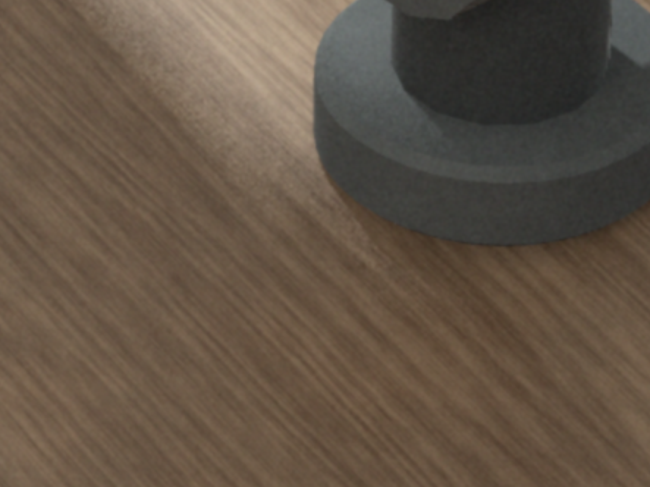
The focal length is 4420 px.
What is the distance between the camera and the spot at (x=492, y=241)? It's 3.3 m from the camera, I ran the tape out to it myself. 3.3 m
